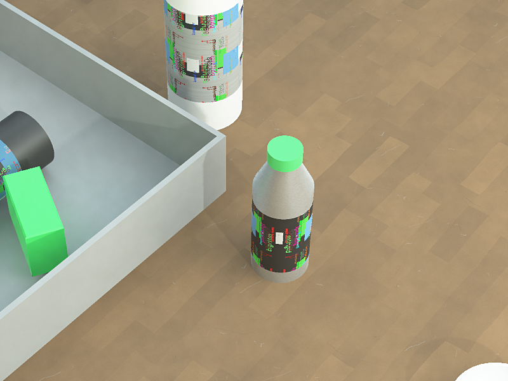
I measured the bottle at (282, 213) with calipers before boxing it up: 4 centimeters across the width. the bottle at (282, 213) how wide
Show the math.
True size ≈ 4.0 cm (given)
So the width is 4.0 cm.
